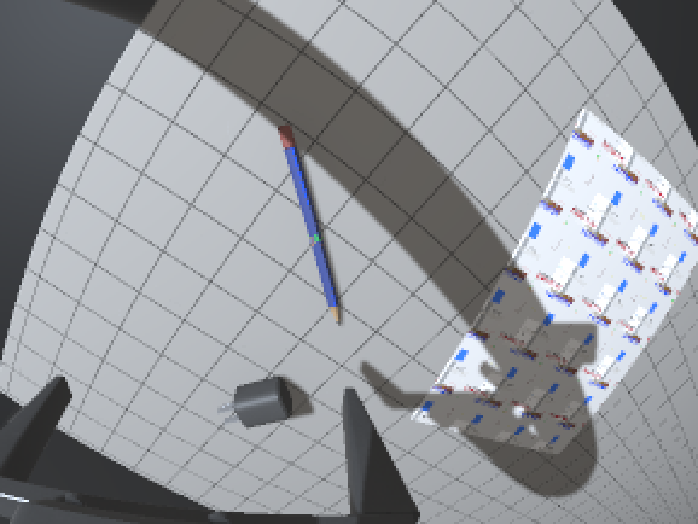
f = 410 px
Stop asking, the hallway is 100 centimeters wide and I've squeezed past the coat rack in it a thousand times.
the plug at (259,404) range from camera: 29 centimeters
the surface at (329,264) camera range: 29 centimeters
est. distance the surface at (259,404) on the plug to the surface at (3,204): 121 centimeters
